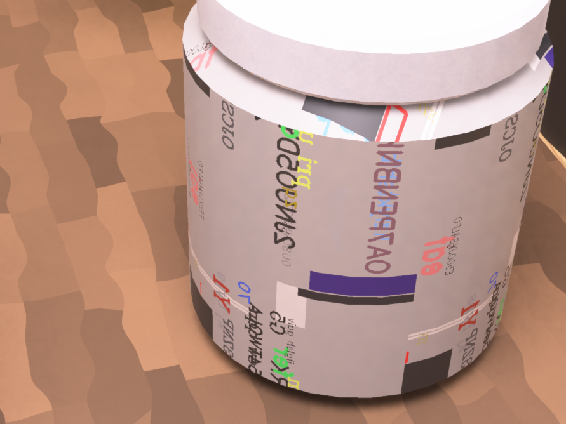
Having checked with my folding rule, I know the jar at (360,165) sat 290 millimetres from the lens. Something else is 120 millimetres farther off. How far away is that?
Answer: 410 millimetres
